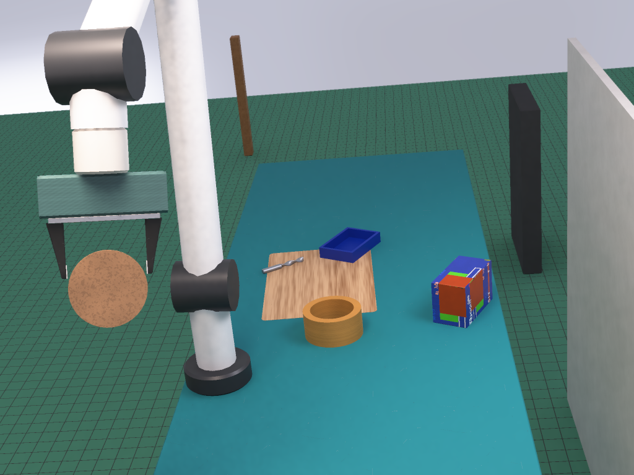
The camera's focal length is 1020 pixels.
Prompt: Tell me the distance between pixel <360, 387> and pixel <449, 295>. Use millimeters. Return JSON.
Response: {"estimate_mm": 251}

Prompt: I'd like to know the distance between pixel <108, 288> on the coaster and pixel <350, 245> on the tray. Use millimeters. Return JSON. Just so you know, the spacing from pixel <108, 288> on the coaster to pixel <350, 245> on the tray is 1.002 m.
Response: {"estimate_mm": 1002}

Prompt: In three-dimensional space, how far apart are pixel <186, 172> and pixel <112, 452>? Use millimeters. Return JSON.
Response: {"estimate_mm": 1585}

